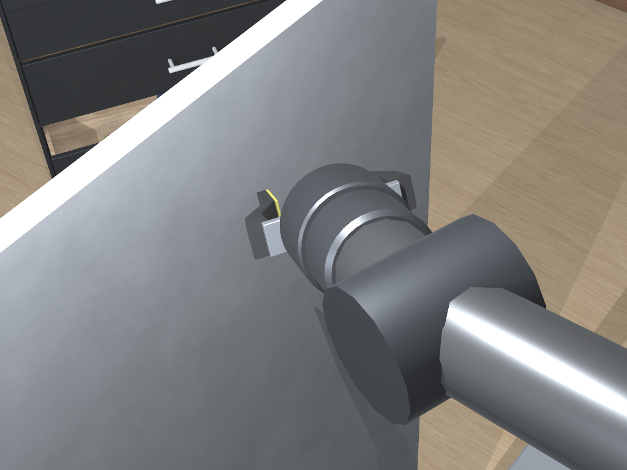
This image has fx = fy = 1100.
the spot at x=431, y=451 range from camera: 199.1 cm
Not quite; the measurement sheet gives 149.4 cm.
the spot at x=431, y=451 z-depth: 149.4 cm
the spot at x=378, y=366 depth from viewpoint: 38 cm
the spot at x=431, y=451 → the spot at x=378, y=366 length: 115 cm
